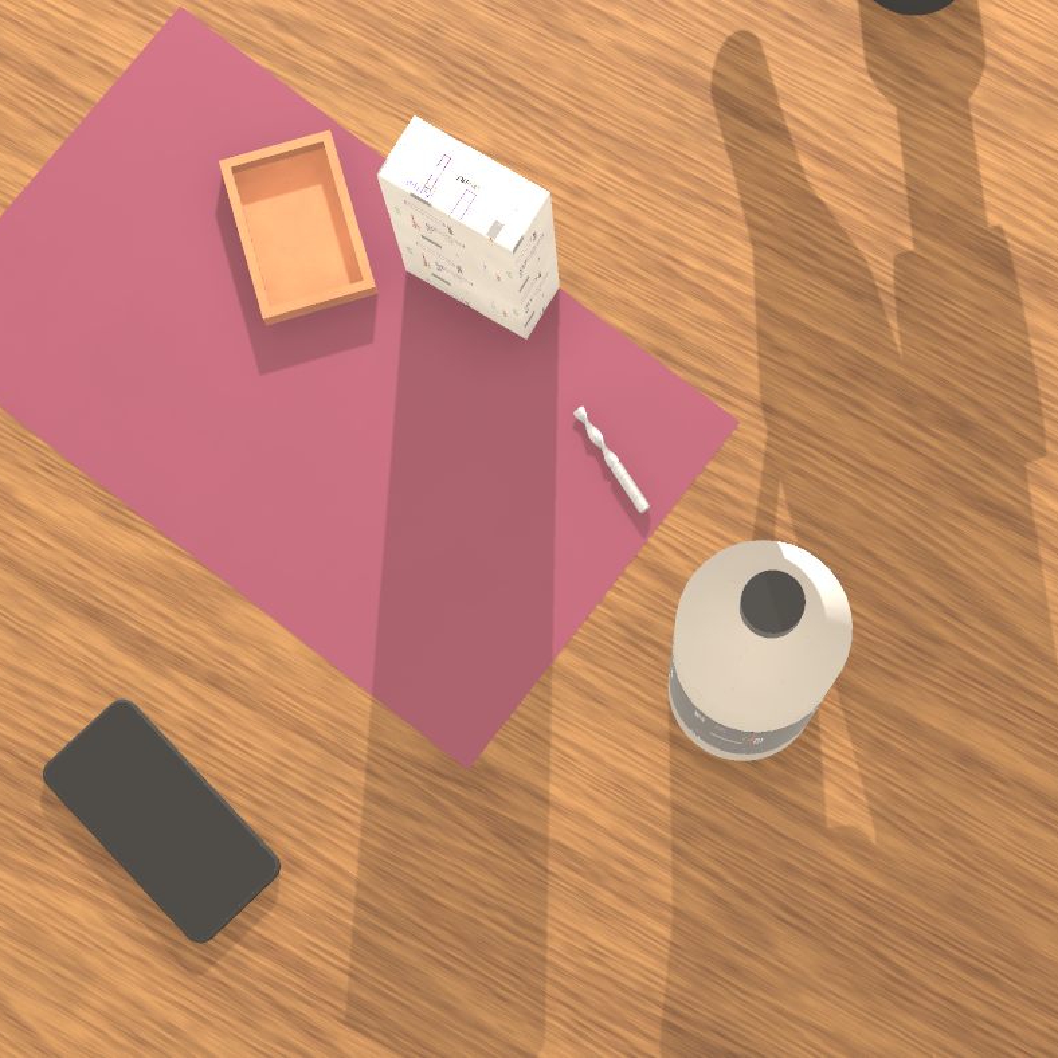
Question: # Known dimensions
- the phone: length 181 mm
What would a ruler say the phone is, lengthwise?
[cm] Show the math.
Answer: Actual size ≈ 18.1 cm (from the question)
So the length is 18.1 cm.
